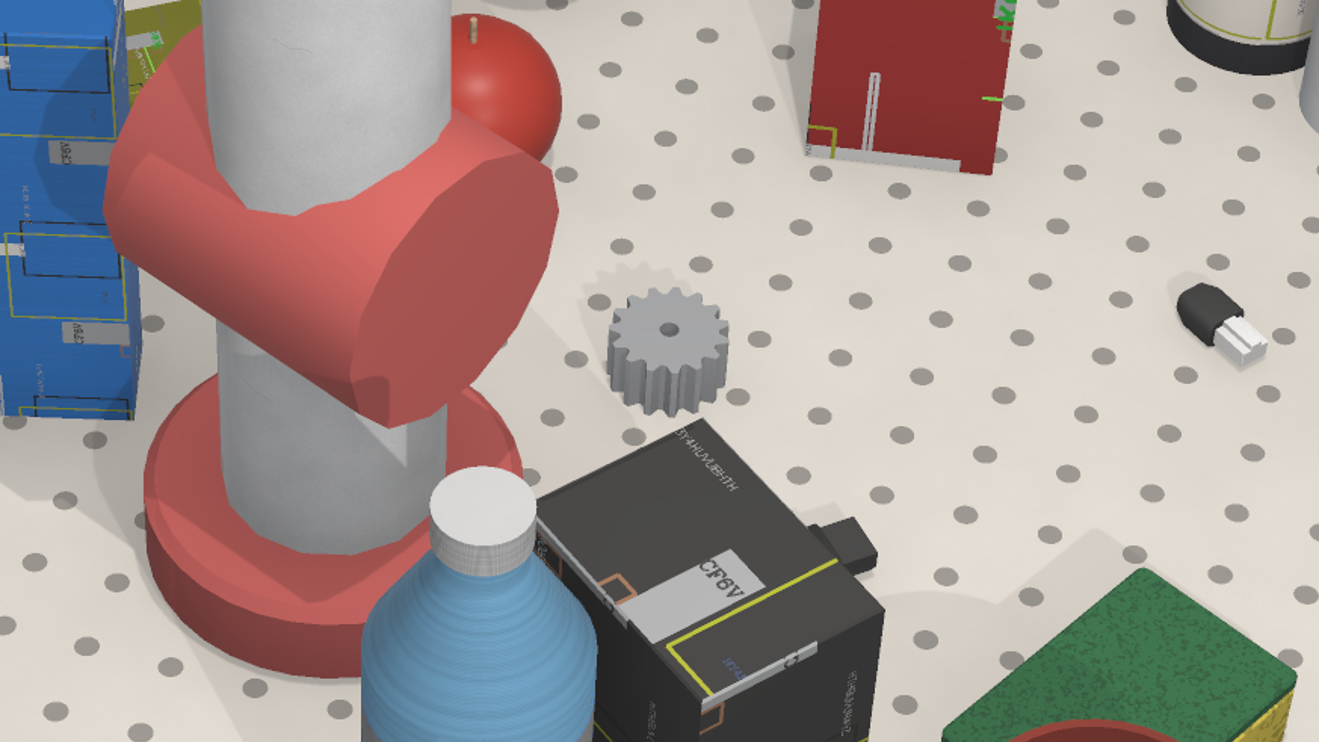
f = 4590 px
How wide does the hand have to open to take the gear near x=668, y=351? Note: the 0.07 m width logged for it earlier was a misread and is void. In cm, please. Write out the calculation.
Depth ~ 157.5 cm
Endpoints: (607, 347), (728, 357)
Apparent size = sqrt((728 - 607)**2 + (357 - 347)**2) = 121 px
Real size = depth * apparent size / focal length = 157.5 * 121 / 4590 = 4.2 cm
